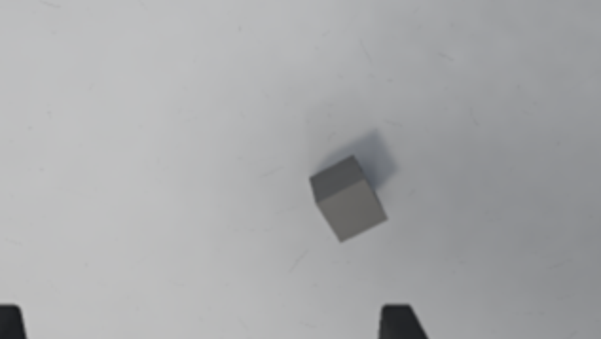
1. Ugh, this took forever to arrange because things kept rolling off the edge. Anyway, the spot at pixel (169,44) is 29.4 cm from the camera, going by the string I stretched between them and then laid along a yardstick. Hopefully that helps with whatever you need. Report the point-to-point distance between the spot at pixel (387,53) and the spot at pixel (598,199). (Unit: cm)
18.3
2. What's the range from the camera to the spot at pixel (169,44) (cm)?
29.4
